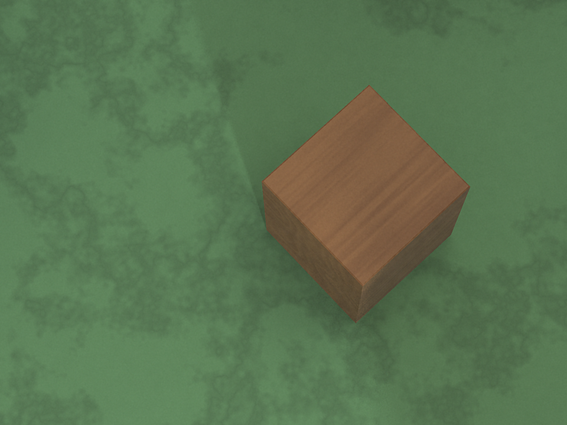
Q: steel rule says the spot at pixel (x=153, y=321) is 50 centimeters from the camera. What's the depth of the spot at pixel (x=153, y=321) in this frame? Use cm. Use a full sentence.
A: The camera depth at the spot at pixel (x=153, y=321) is 50 centimeters.
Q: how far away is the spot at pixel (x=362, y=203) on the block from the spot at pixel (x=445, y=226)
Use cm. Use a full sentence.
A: The spot at pixel (x=362, y=203) on the block and the spot at pixel (x=445, y=226) are 4.1 centimeters apart.
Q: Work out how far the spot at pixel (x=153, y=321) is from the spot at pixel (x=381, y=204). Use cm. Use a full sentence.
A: The segment joining the spot at pixel (x=153, y=321) and the spot at pixel (x=381, y=204) has a length of 9.4 centimeters.
